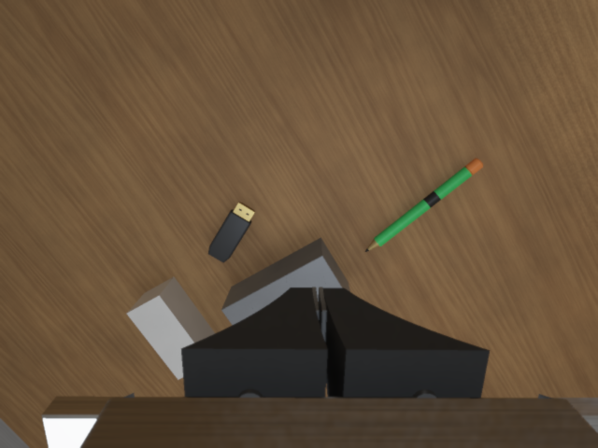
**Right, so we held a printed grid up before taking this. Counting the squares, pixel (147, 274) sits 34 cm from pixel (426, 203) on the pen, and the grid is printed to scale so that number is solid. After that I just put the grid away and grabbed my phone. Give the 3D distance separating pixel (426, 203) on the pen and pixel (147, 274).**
It's 34 cm, as stated.

